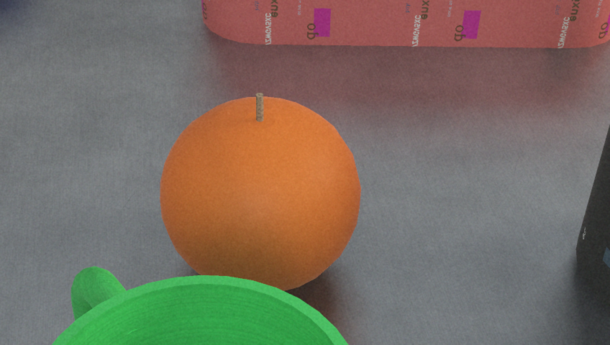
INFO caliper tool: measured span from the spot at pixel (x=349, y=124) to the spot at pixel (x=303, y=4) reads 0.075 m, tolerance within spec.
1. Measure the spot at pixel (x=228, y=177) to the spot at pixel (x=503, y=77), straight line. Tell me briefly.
0.203 m
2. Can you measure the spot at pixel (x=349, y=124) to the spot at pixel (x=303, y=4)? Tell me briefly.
Straight line: 0.075 m.
